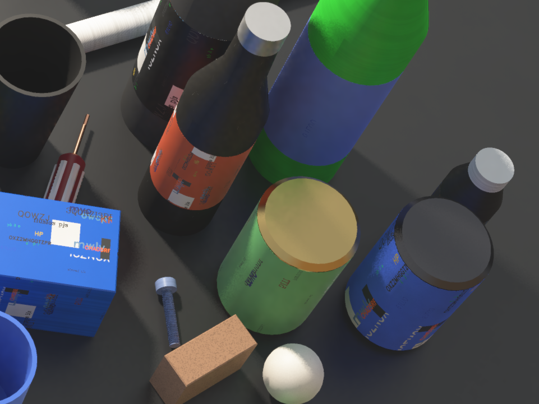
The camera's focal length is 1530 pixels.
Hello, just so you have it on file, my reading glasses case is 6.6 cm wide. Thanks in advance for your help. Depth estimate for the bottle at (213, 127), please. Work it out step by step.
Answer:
True size ≈ 5.9 cm
Edge pixels: (179, 98), (257, 137)
Size in pixels = √((257 − 179)² + (137 − 98)²) = 87 px
Distance = focal length × true size / size in pixels = 1530 × 5.9 / 87 = 103.8 cm
